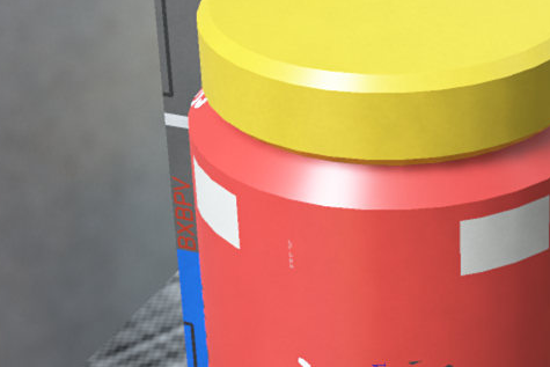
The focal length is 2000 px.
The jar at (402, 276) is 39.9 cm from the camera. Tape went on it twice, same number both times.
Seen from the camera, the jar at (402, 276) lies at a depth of 39.9 cm.
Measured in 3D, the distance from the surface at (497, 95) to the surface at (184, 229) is 15.8 cm.
